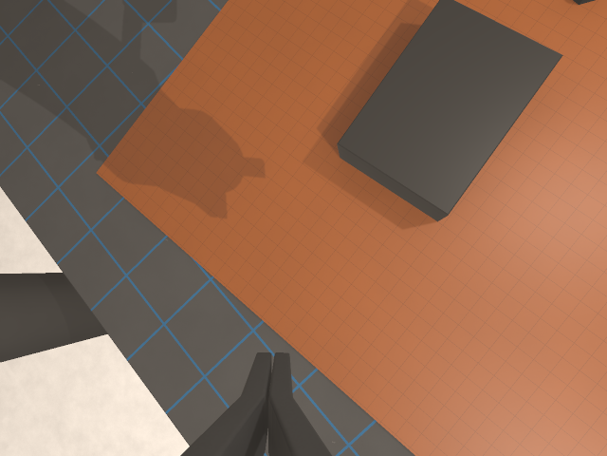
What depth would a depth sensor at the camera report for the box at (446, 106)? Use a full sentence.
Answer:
The distance between the lens and the box at (446, 106) is 24.3 cm.
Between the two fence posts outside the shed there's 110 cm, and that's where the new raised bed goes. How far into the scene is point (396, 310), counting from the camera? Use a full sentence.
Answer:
The camera sees point (396, 310) at a depth of 26.8 cm.
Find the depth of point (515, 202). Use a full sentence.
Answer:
The range from the camera to point (515, 202) is 26.2 cm.
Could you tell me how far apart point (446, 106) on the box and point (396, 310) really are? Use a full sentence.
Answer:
The segment joining point (446, 106) on the box and point (396, 310) has a length of 15 cm.
